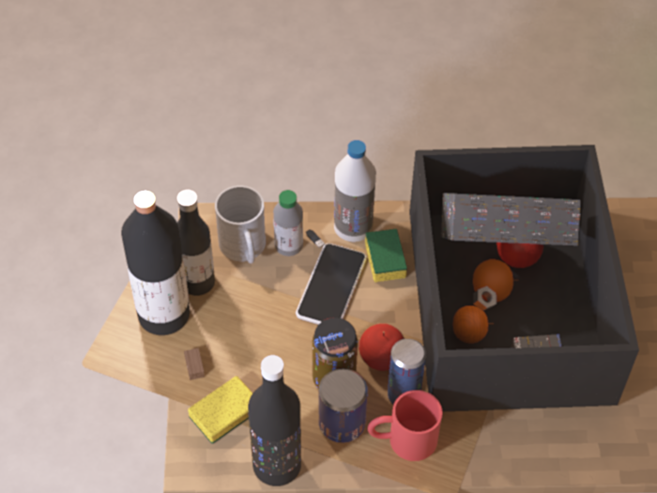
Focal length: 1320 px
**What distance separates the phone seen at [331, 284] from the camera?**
The camera is 223 cm from the phone seen at [331, 284].

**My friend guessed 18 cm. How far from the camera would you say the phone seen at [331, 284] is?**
Maybe 223 cm.

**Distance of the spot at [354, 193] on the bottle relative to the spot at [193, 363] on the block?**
Estimated: 38 cm.

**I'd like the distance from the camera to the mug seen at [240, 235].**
The depth is 221 cm.

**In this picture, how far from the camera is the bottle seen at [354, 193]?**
Close to 219 cm.

